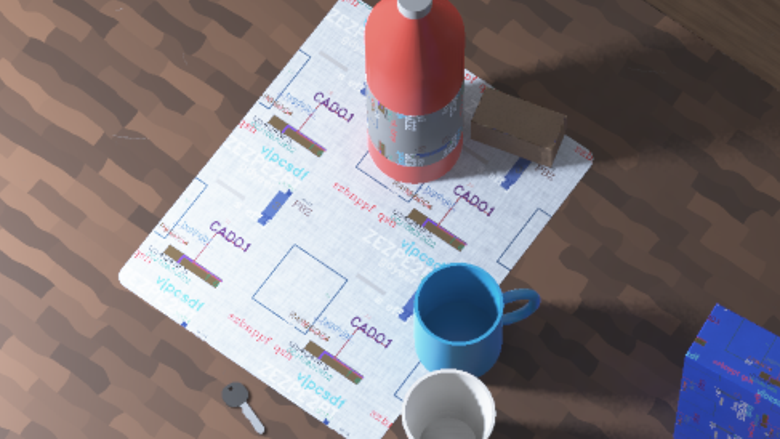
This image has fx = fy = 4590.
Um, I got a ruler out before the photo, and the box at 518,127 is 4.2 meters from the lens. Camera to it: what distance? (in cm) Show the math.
Depth ≈ 420.0 cm, as given
Answer: 420.0 cm
